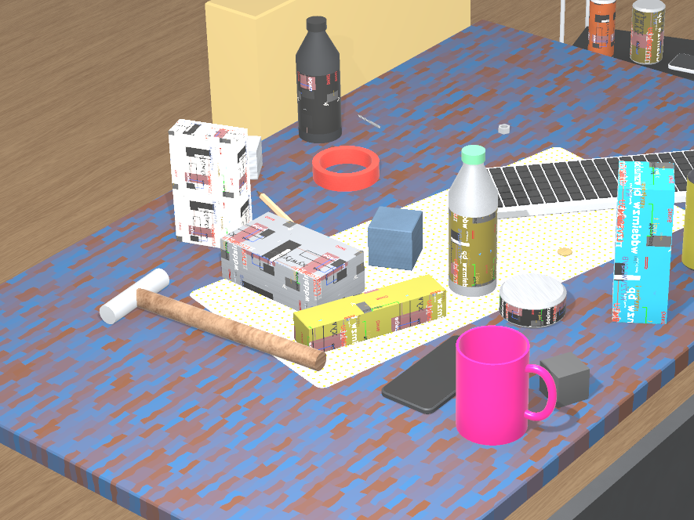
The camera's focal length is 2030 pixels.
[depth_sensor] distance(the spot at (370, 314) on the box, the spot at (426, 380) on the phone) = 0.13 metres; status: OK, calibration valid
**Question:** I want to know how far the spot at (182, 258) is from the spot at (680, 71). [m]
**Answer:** 1.68 metres.

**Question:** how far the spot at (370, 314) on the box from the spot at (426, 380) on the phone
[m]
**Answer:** 0.13 metres.

